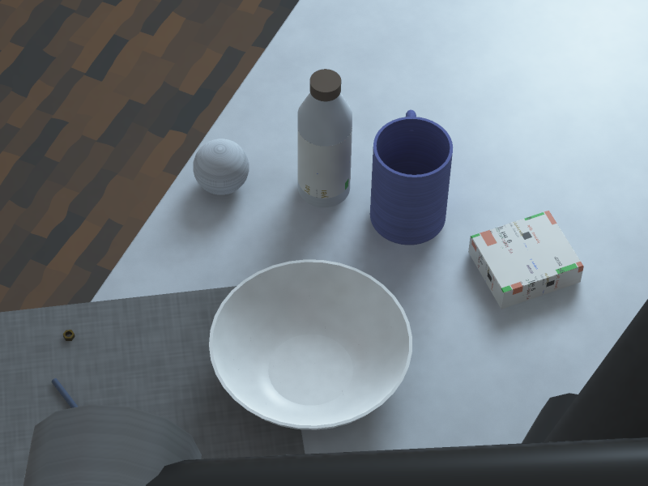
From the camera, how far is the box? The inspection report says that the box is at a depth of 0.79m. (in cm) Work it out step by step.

Depth = 79.0 cm (given)
No estimate is needed, so the answer is 79.0 cm.
